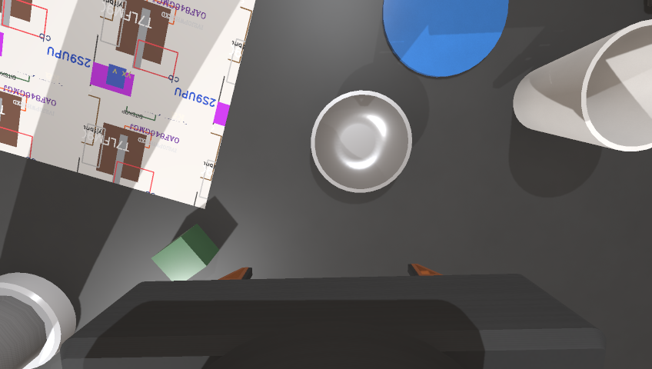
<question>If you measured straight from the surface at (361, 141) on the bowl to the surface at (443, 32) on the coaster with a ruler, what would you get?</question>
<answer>Straight line: 10.7 centimeters.</answer>
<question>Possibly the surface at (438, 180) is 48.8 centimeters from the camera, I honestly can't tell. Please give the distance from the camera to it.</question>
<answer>26.1 centimeters, roughly.</answer>
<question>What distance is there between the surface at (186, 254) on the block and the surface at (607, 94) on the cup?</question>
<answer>Around 35 centimeters.</answer>
